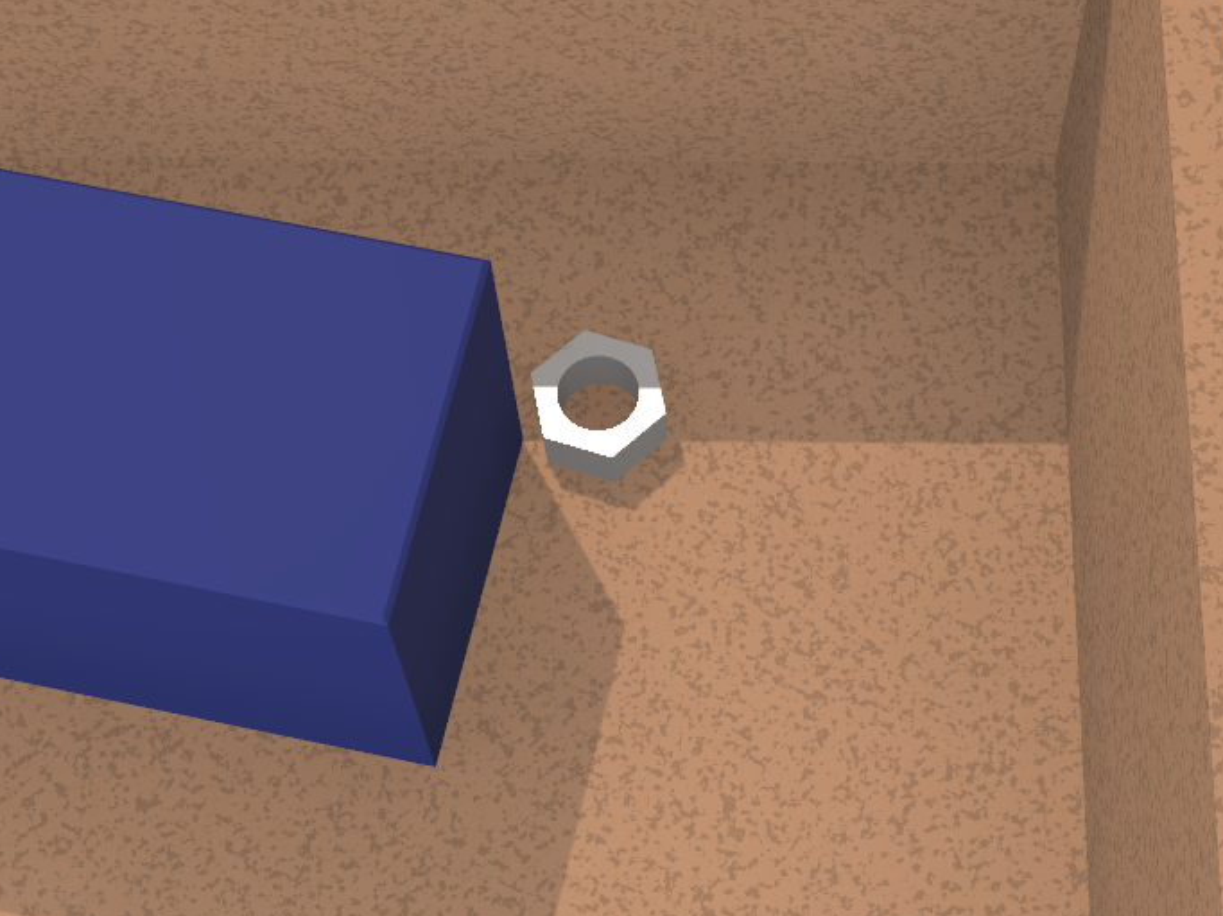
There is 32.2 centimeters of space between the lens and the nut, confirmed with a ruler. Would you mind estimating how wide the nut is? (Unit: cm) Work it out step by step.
Distance from the camera ≈ 32.2 cm (from the question)
Endpoints: (540, 417), (660, 393)
Span in the image = √((660 − 540)² + (417 − 393)²) = 122 px
Focal length ≈ 2830 px
Actual span = distance from the camera × span in the image ÷ focal length = 32.2 × 122 ÷ 2830 = 1.4 cm
